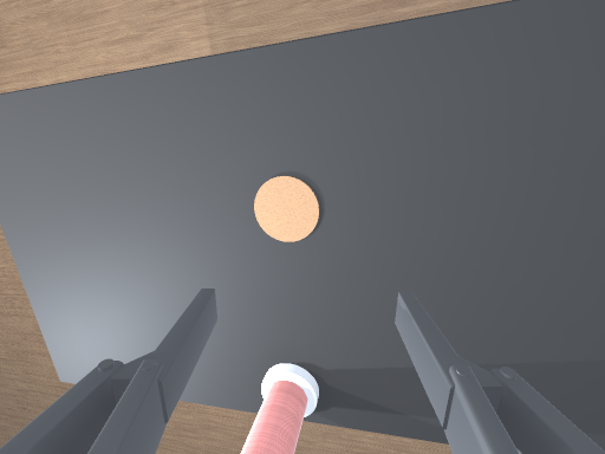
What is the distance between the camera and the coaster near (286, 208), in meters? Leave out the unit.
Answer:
0.392
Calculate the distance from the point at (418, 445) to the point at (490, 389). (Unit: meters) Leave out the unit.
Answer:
1.813
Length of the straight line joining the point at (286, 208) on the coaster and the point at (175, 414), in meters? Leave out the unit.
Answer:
2.078
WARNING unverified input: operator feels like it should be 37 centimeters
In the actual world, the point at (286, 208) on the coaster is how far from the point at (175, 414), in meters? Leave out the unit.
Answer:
2.078
